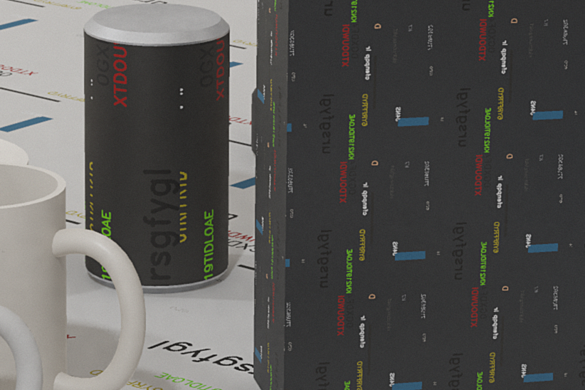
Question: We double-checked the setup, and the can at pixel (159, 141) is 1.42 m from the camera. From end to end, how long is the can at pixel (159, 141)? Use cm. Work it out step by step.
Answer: Distance ≈ 142.0 cm (your figure)
Edges: (156, 3), (156, 293)
Size in pixels = 293 - 3 = 290 px
Focal length ≈ 3110 px
Real size = distance × size in pixels / focal length = 142.0 × 290 / 3110 = 13.2 cm
